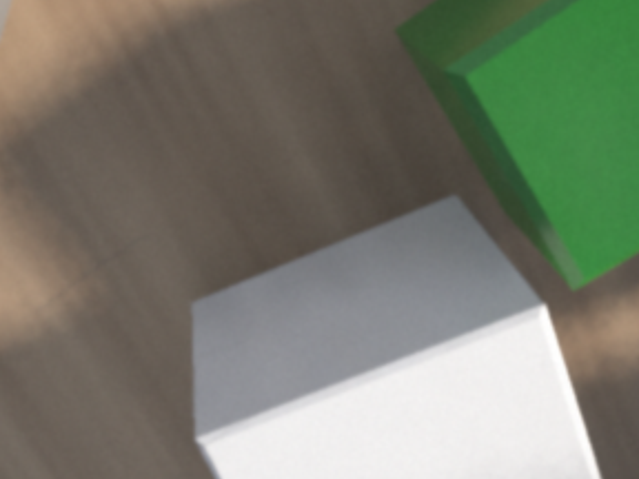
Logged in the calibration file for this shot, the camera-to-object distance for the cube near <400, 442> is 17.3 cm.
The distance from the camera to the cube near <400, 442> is 17.3 cm.
